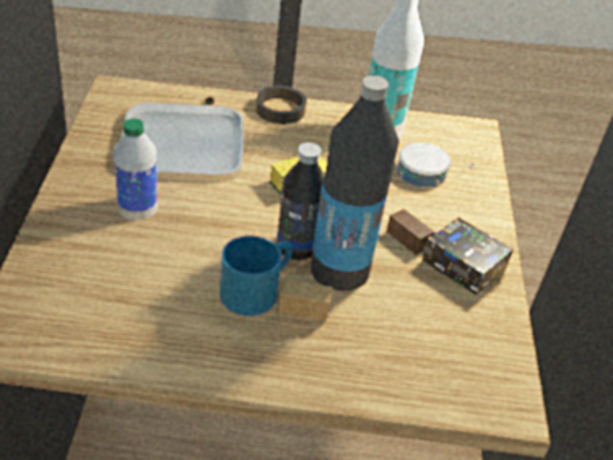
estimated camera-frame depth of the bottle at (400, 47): 135.6 cm.
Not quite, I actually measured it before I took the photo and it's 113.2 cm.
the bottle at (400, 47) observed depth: 113.2 cm.
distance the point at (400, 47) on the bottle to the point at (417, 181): 17.7 cm.
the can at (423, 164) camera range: 115.7 cm.
